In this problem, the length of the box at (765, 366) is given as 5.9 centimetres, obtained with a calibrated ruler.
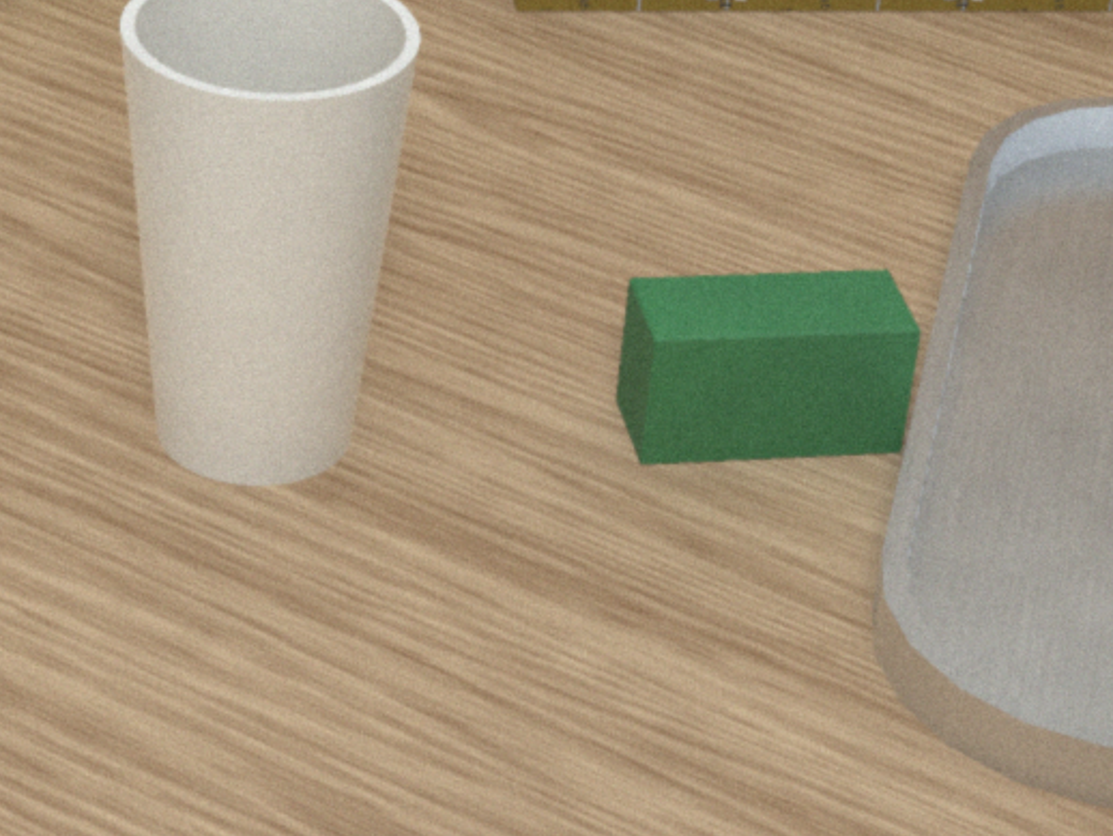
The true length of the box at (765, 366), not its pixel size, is 5.9 centimetres.
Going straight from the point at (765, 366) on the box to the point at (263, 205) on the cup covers 11.1 centimetres.
